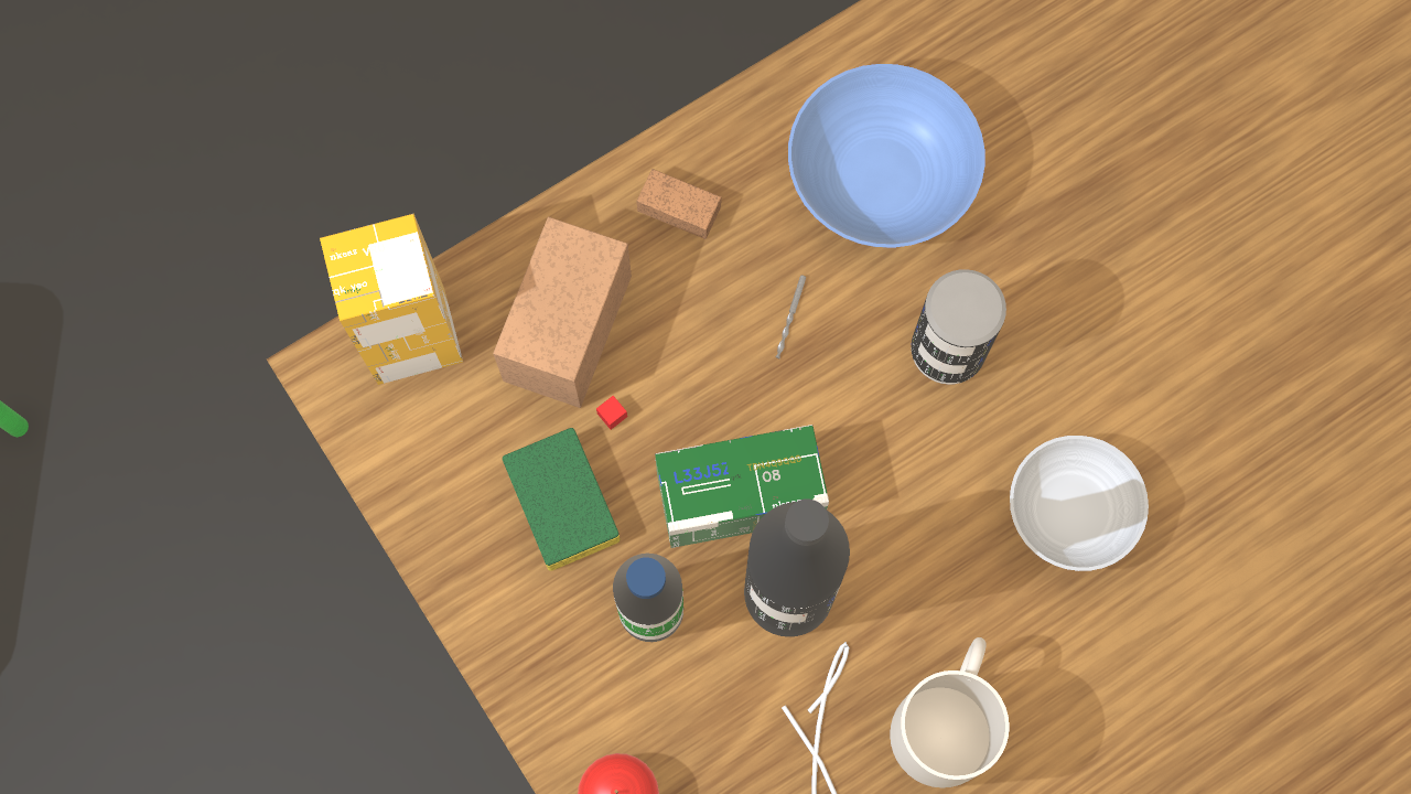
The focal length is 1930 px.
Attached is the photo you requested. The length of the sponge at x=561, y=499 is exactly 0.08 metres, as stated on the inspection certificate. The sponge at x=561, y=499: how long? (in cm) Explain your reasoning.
True size = 8.0 cm (from the question)
There's nothing to calculate: the length is 8.0 cm.
